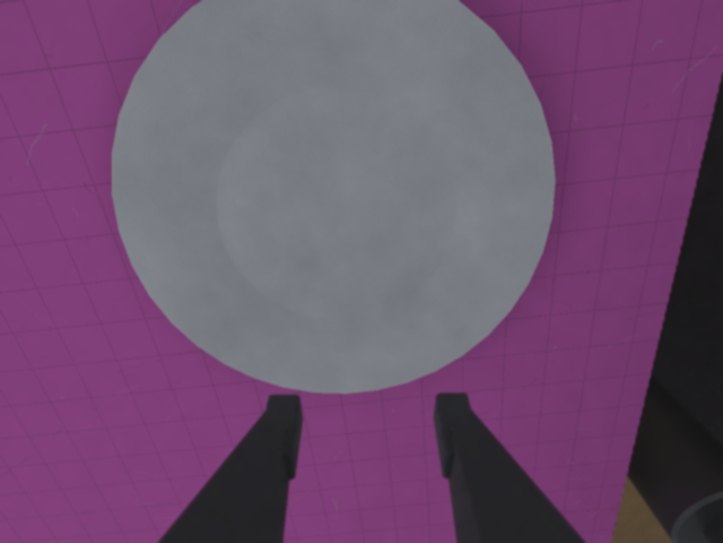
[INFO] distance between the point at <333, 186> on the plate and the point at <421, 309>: 3.9 inches
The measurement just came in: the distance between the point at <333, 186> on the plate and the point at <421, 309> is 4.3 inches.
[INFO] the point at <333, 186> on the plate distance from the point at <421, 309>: 4.3 inches
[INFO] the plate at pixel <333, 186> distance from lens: 10.7 inches
